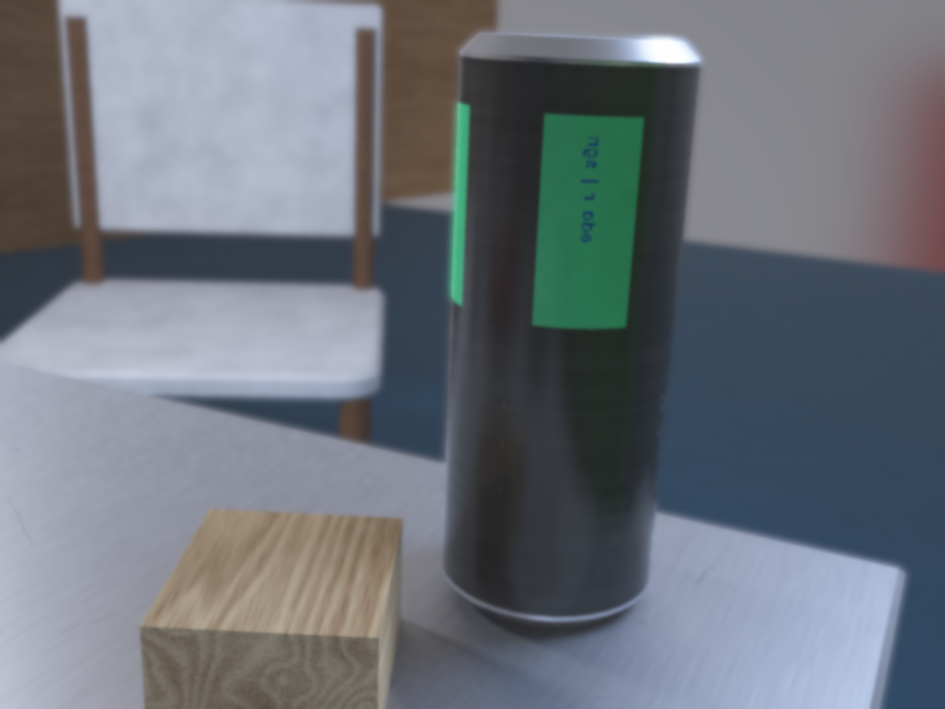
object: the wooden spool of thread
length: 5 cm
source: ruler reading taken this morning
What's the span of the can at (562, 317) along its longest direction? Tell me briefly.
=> The overall length of the can at (562, 317) works out to 13 cm.
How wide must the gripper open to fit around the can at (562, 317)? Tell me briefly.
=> The width of the can at (562, 317) is 5 cm.
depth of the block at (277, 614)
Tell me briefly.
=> The camera is separated from the block at (277, 614) by 21 cm.
